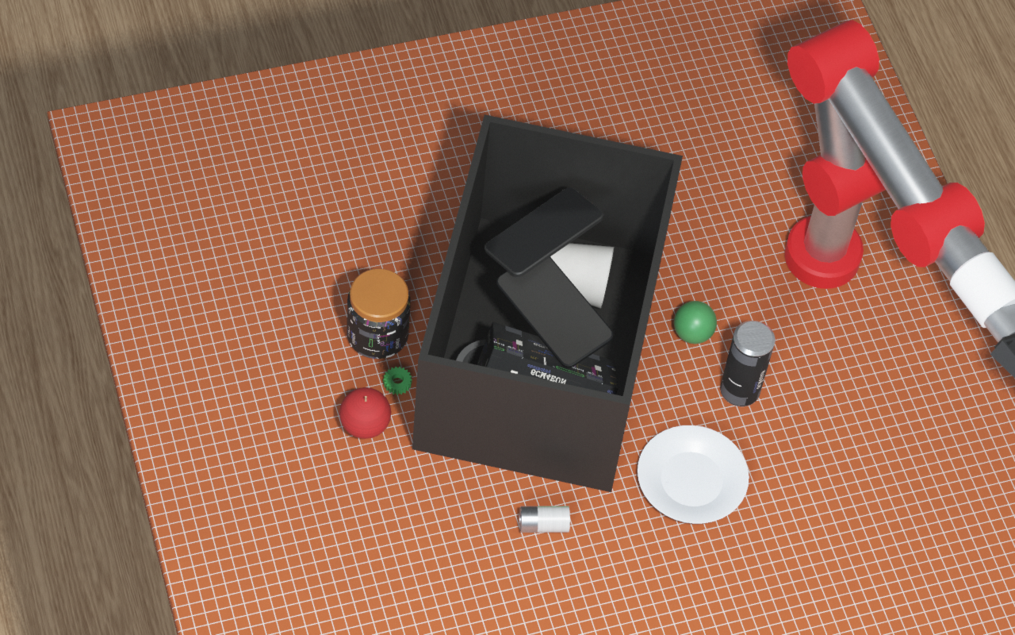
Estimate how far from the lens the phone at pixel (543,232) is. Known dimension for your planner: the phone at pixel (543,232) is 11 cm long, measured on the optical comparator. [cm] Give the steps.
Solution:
Actual size ≈ 11.0 cm (as stated)
Endpoints: (499, 263), (589, 200)
Size in pixels = √((589 − 499)² + (263 − 200)²) = 110 px
Focal length ≈ 2550 px
Distance = focal length × actual size ÷ size in pixels = 2550 × 11.0 ÷ 110 = 255.0 cm
